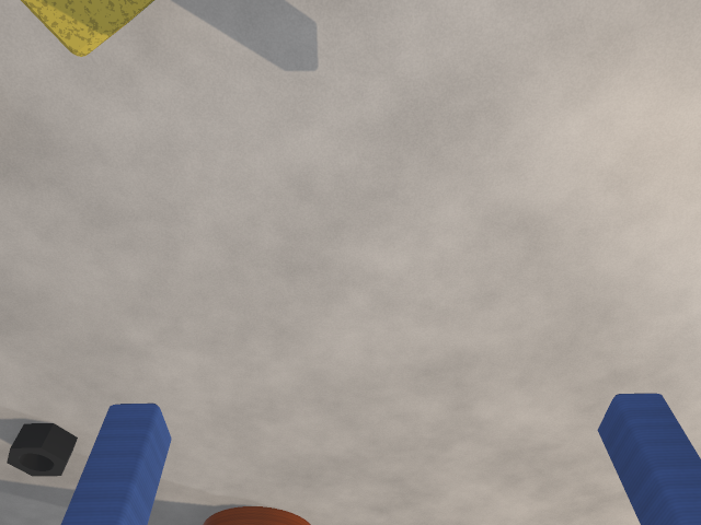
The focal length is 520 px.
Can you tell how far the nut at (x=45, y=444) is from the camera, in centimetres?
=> 30.9 centimetres
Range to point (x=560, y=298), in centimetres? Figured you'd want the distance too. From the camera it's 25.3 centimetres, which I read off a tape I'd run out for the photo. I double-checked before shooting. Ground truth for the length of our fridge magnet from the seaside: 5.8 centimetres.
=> 25.3 centimetres
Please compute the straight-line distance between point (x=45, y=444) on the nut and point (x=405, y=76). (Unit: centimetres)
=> 29.6 centimetres
